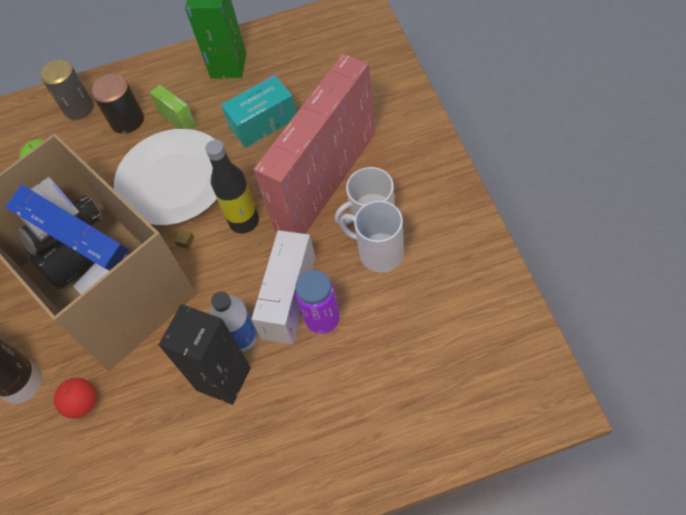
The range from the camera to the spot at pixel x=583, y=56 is 2368 millimetres.
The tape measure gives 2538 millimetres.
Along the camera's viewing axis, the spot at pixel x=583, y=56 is 2538 millimetres out.
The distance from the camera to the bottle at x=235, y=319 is 1258 millimetres.
